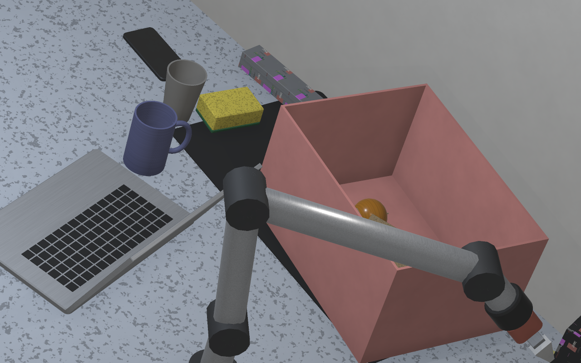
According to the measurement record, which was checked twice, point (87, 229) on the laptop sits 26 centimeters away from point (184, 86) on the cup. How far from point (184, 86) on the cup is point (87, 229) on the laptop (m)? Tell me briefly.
It comes to 0.26 m.
